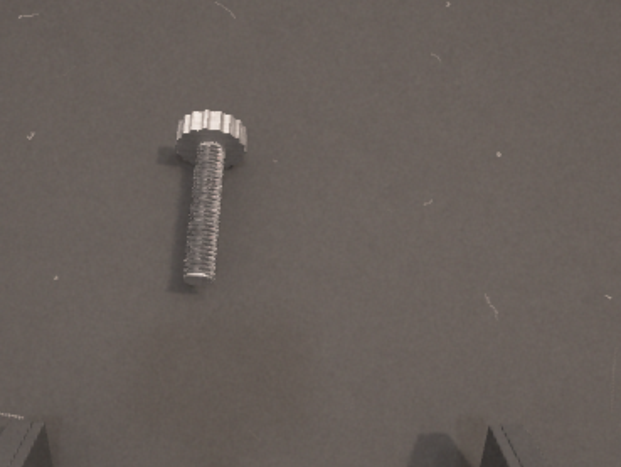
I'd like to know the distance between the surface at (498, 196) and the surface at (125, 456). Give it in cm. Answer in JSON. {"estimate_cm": 12.2}
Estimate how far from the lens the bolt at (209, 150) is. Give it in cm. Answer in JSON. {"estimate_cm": 14.7}
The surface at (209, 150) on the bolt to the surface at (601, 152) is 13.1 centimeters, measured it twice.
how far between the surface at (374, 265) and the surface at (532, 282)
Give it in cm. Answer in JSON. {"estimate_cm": 4.7}
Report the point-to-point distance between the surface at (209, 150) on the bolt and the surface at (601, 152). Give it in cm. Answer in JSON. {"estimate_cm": 13.1}
